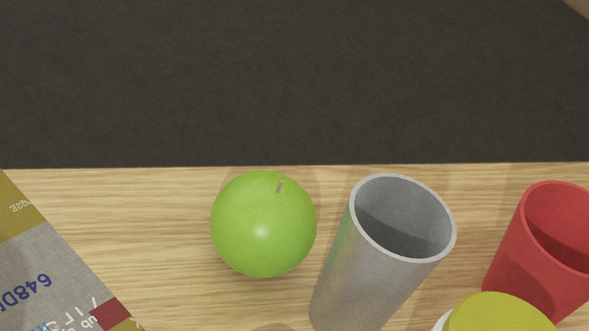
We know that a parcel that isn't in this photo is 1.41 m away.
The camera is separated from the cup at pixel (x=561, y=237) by 0.68 m.
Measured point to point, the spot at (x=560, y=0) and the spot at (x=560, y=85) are 0.42 m apart.
